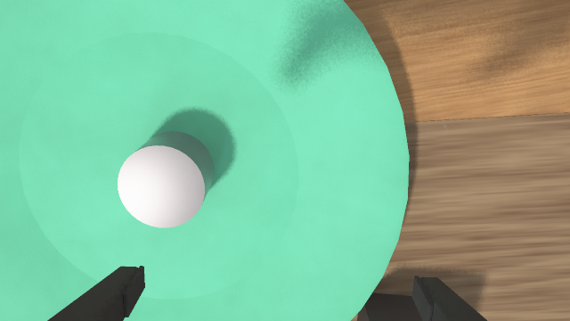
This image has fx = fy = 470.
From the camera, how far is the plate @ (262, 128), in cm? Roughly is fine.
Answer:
25
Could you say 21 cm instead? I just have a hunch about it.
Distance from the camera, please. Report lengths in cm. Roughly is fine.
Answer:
25
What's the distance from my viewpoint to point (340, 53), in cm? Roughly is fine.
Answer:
23
